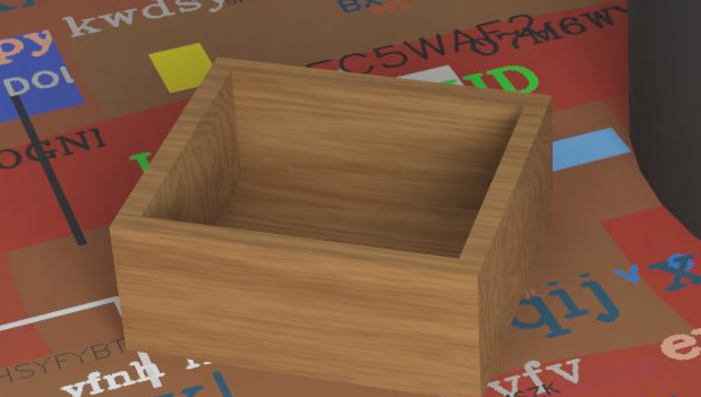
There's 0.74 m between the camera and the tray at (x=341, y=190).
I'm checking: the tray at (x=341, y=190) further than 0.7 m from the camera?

Yep.

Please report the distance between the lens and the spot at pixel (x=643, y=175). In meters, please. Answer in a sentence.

The range from the camera to the spot at pixel (x=643, y=175) is 0.74 m.

